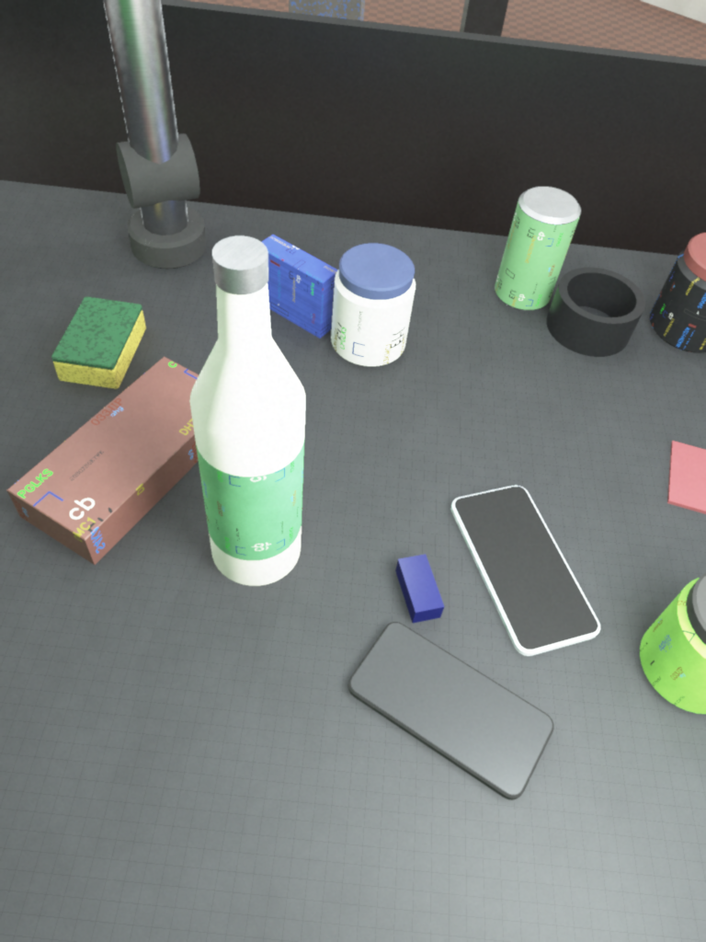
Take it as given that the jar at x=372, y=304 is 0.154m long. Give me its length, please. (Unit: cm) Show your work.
True size = 15.4 cm (as stated)
No estimate is needed, so the answer is 15.4 cm.
